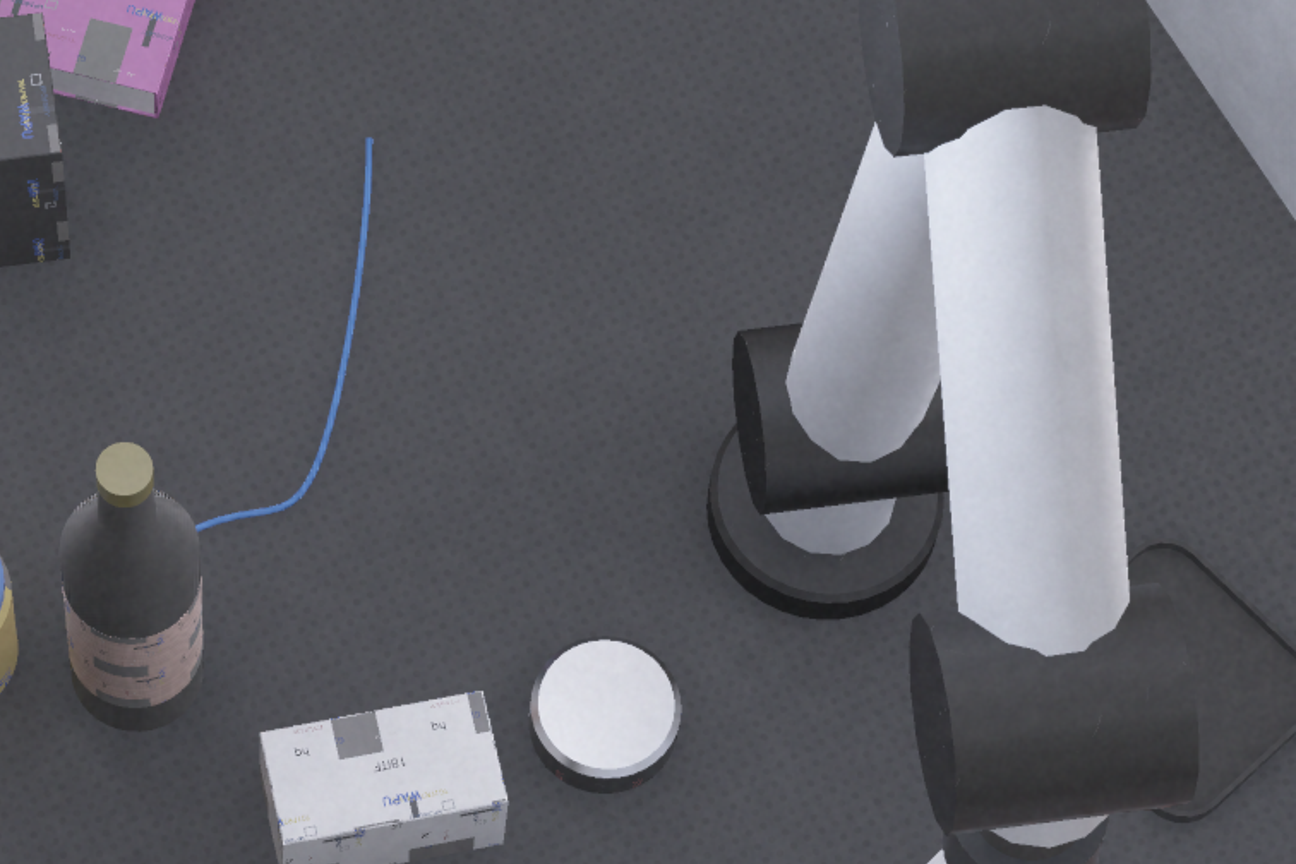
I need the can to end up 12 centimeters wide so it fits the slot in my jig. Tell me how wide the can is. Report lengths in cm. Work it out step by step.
Depth ≈ 306.3 cm
Opposite edges: (530, 714), (679, 714)
Apparent size = 679 - 530 = 149 px
Focal length ≈ 5440 px
Physical size = depth × apparent size / focal length = 306.3 × 149 / 5440 = 8.4 cm
